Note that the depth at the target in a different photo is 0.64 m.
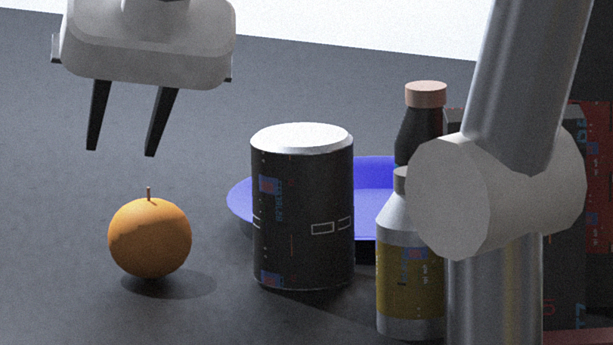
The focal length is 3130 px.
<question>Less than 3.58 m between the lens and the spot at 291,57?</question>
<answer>yes</answer>
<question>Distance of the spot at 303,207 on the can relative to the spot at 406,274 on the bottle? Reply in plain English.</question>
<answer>Around 0.12 m.</answer>
